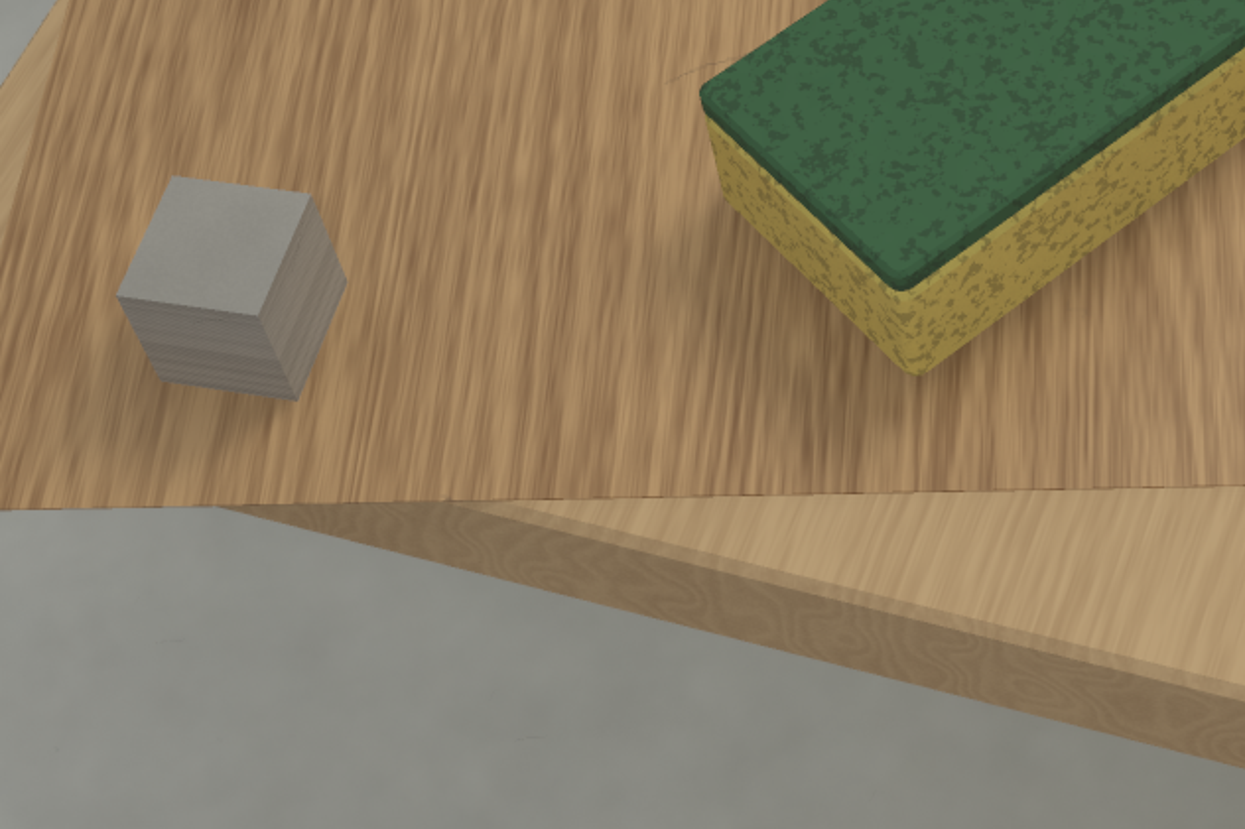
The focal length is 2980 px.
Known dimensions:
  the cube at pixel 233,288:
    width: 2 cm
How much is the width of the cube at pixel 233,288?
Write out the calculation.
Physical size: about 2.0 cm, as given
So the width is 2.0 cm.
